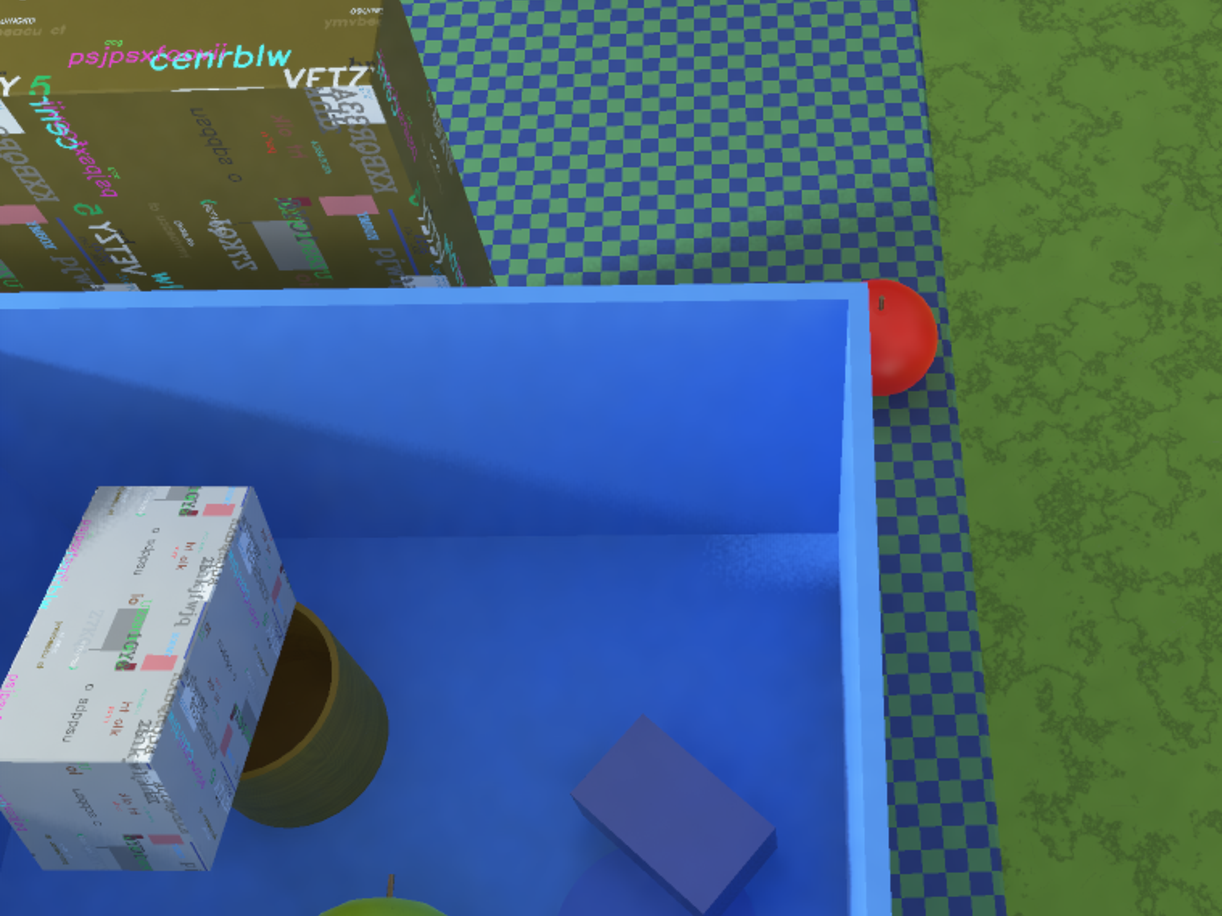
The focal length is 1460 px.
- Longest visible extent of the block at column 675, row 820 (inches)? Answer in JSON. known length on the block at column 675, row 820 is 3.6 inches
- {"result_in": 3.6}
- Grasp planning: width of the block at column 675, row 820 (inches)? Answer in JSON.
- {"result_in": 2.1}
